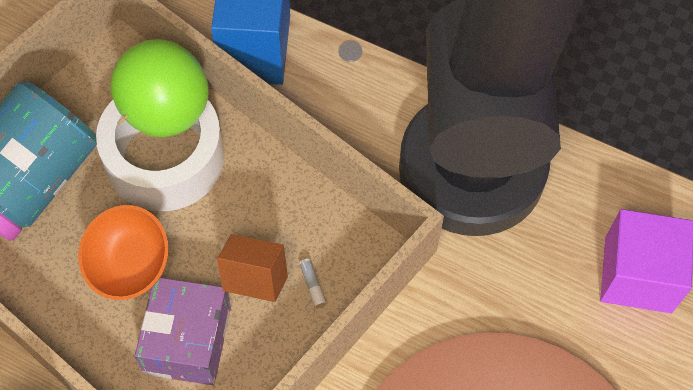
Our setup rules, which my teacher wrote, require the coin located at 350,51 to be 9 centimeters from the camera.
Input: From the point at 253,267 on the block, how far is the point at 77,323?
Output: 18.2 centimeters
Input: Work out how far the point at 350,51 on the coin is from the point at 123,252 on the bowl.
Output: 30.5 centimeters
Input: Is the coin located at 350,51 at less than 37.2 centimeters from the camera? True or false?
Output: false
